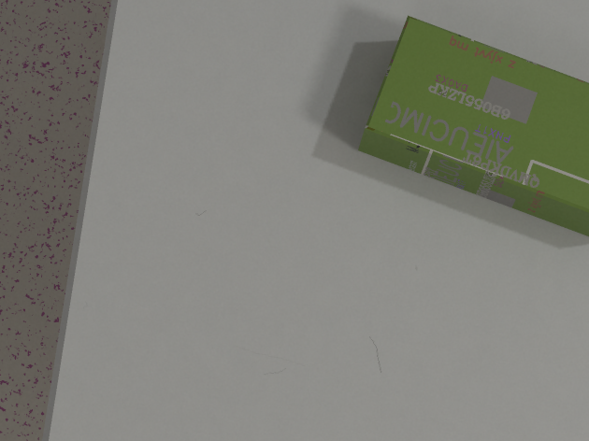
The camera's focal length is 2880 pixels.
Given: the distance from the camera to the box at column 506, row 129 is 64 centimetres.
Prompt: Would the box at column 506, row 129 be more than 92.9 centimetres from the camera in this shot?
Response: No

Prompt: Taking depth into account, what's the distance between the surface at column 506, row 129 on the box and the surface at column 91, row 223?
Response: About 9.5 centimetres

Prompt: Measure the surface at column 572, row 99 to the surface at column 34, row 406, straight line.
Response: About 71.2 centimetres

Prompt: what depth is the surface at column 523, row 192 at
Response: About 63.9 centimetres

